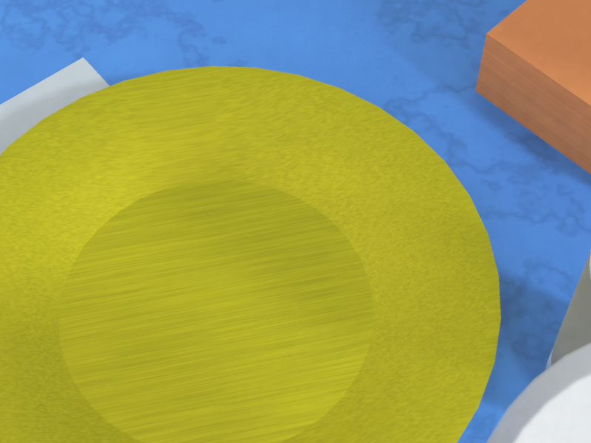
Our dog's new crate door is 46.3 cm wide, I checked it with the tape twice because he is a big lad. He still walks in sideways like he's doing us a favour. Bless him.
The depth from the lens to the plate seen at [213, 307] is 42.4 cm.
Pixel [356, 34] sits 49.8 cm from the camera.
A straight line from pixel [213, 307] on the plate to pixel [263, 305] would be 1.7 cm long.
